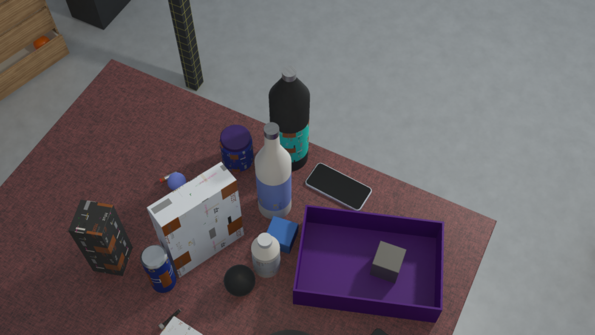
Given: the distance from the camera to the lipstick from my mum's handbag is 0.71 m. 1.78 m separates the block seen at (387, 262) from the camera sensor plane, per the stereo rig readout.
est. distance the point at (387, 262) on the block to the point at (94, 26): 2.86 m
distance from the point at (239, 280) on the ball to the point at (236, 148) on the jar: 0.39 m
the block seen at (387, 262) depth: 1.78 m
